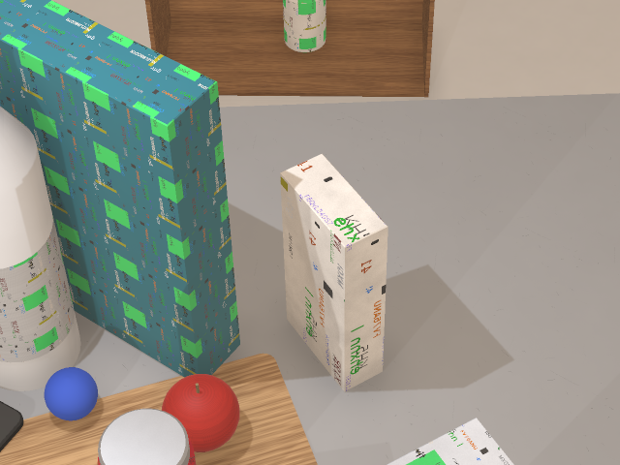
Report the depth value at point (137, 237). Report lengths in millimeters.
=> 1067 millimeters
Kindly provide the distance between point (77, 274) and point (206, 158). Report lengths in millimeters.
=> 223 millimeters
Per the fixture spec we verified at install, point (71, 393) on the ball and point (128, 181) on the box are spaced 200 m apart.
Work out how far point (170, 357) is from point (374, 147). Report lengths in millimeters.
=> 315 millimeters
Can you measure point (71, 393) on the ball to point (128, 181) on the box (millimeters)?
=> I think there's been a mix-up: it looks like 199 millimeters, not 200 m.
